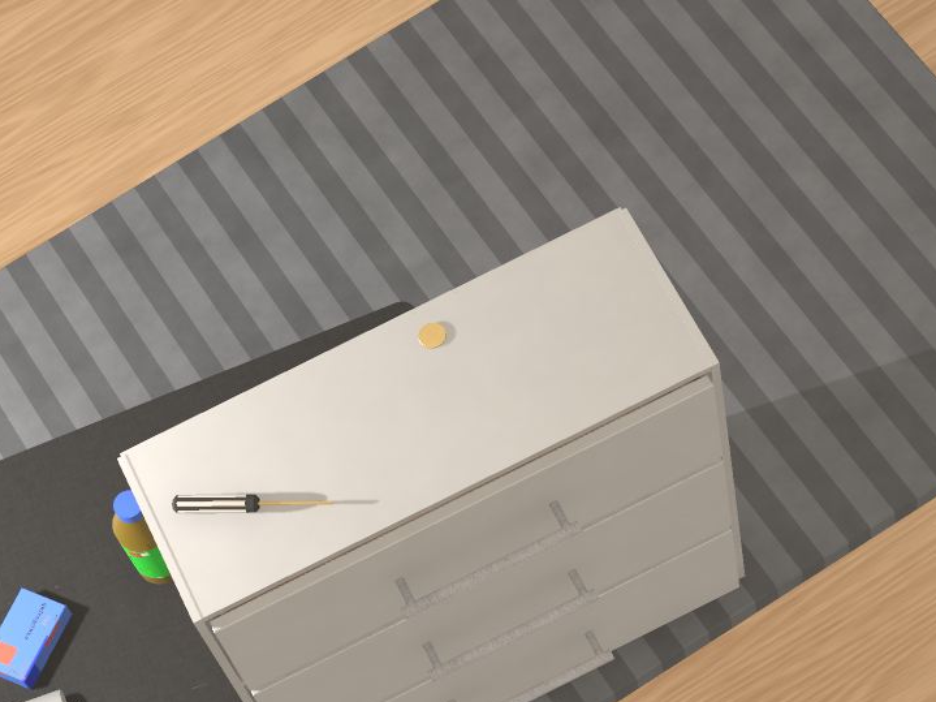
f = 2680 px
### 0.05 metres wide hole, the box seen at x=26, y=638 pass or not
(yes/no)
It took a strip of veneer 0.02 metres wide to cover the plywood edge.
no

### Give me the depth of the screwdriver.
2.24 metres

